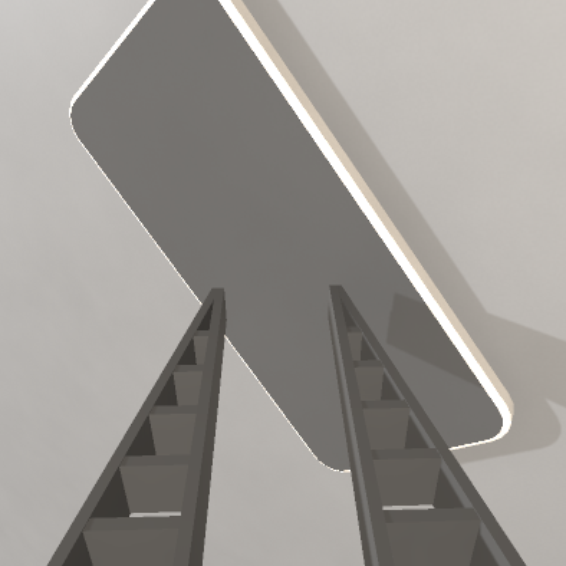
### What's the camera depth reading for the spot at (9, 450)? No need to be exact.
35 centimetres

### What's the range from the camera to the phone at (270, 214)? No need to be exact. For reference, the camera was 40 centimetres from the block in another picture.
17 centimetres

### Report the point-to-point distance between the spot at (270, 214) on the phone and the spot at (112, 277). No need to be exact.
9 centimetres

